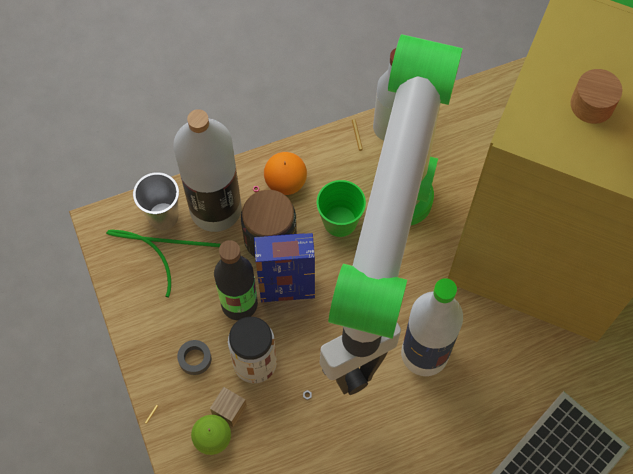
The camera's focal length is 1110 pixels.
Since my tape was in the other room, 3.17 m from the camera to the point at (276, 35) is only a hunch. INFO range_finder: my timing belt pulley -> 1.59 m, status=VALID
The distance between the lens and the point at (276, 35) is 2.91 m.
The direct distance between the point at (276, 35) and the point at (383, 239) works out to 1.7 m.
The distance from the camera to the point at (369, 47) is 2.9 m.
